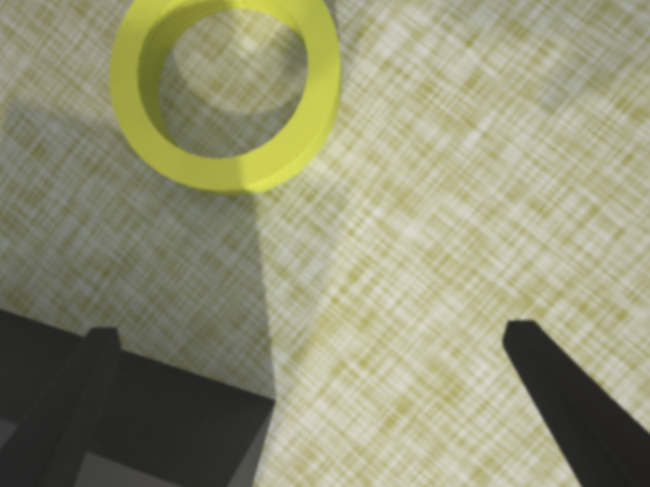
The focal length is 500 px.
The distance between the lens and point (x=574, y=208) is 22.5 cm.
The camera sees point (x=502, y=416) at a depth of 22.5 cm.
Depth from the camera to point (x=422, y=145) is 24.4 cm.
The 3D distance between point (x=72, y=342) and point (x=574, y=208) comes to 24.8 cm.
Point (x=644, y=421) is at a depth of 23.4 cm.
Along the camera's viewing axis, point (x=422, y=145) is 24.4 cm out.
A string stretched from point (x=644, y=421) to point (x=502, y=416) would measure 6 cm.
